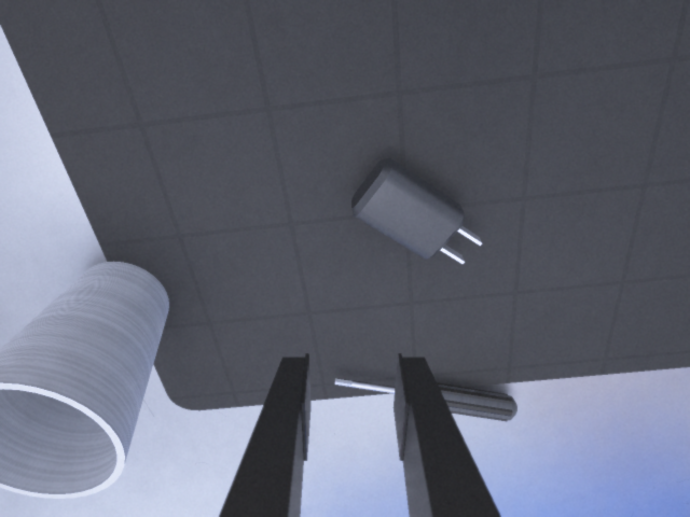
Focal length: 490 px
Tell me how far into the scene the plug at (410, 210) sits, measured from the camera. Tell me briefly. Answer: Approximately 8.6in.
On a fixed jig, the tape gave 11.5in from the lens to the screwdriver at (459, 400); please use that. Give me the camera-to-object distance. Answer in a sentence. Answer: I'll go with the given 11.5in.
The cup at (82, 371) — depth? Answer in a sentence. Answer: It's 7.3in away.
